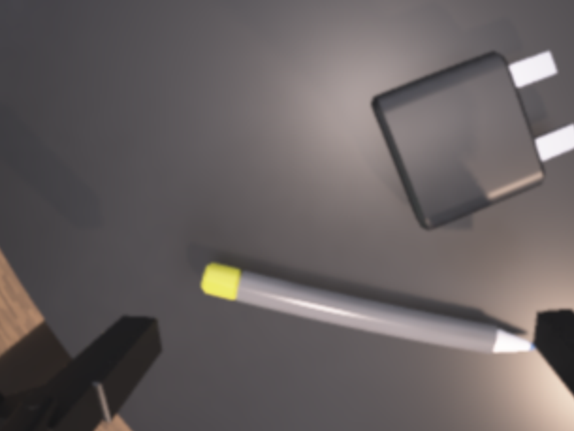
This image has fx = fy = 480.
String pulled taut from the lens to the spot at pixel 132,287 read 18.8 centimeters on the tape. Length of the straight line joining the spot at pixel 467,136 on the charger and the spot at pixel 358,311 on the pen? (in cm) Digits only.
7.2
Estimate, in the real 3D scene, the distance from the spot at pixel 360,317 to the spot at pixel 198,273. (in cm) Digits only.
6.4
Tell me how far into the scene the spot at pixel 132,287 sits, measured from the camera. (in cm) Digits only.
18.8
